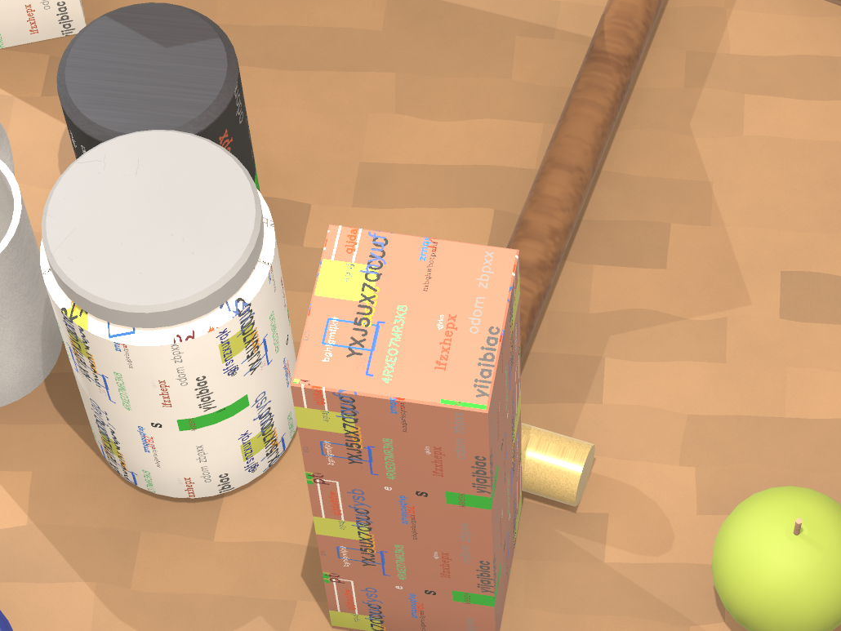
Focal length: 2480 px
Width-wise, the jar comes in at 8.7 cm.
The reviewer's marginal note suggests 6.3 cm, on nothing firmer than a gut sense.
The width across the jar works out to 8.7 cm.
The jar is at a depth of 90.8 cm.
